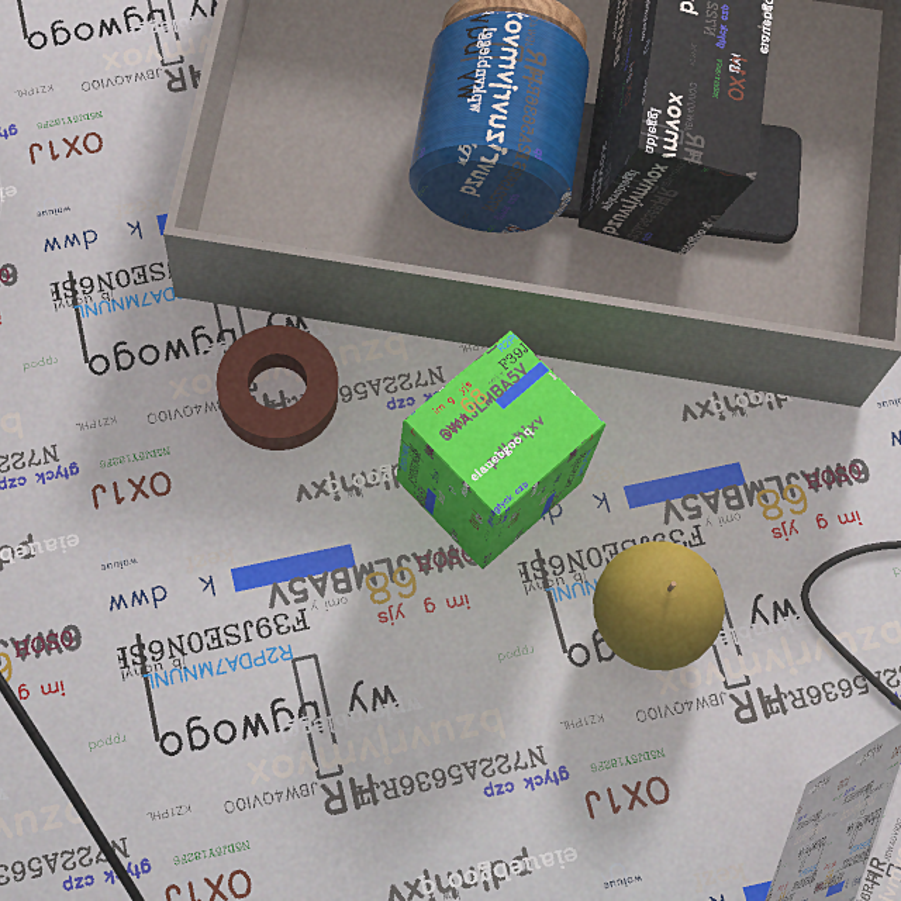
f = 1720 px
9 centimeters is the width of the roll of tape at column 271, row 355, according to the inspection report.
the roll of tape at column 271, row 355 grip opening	9 centimeters
